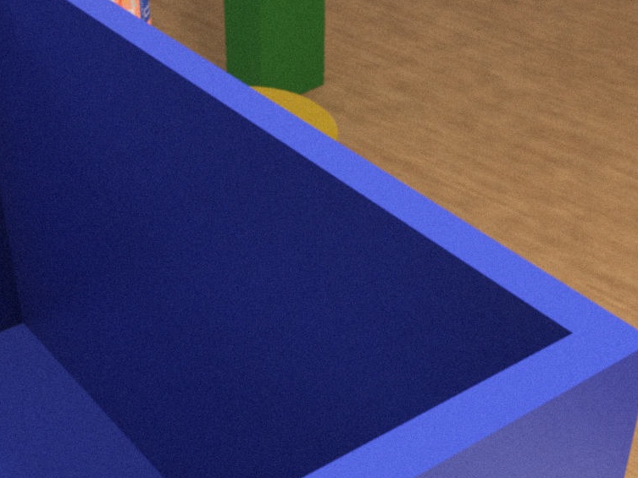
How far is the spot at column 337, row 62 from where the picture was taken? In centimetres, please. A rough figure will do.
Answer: 288 centimeters.
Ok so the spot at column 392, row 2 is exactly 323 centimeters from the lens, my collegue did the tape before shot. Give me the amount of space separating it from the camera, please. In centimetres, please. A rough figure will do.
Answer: 323 centimeters.
